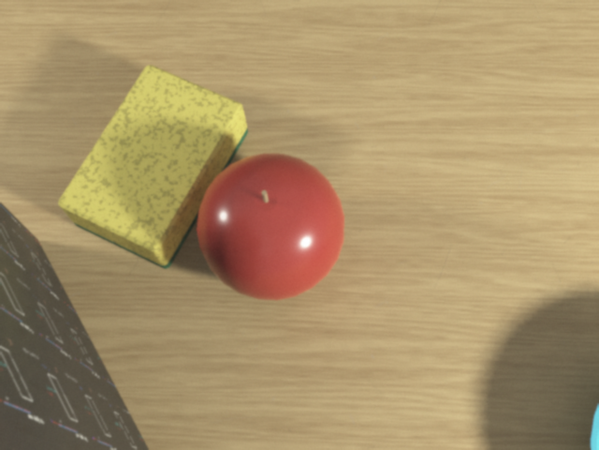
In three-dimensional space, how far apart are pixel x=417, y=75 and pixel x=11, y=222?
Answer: 27 cm
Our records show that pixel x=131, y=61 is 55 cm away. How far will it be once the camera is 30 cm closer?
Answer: 25 cm
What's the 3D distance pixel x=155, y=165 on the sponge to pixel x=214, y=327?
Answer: 10 cm
